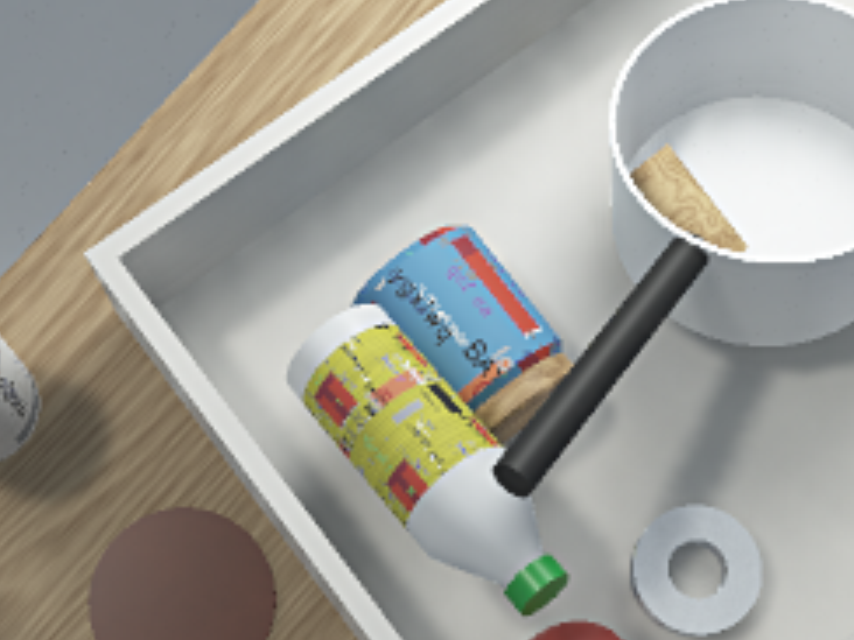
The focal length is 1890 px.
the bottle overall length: 179 mm
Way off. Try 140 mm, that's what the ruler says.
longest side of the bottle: 140 mm
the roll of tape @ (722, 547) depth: 800 mm
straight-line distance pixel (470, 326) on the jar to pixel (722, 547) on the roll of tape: 145 mm
